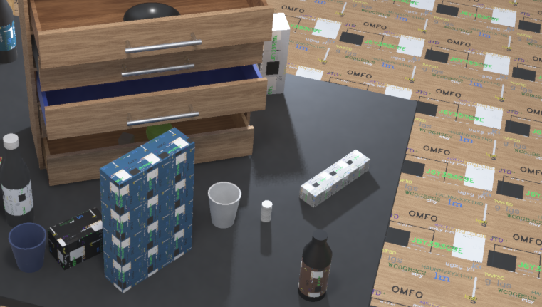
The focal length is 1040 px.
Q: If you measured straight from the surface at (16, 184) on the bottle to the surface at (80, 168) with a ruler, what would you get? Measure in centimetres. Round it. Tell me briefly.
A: roughly 20 cm
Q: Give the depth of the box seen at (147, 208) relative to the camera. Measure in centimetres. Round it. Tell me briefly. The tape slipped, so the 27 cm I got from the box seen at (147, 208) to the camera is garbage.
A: Depth: 204 cm.
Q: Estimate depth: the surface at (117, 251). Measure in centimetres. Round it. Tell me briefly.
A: Roughly 207 cm from the viewpoint.
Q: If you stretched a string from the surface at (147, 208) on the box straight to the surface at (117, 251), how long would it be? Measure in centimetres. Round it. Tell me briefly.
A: The distance is about 11 cm.
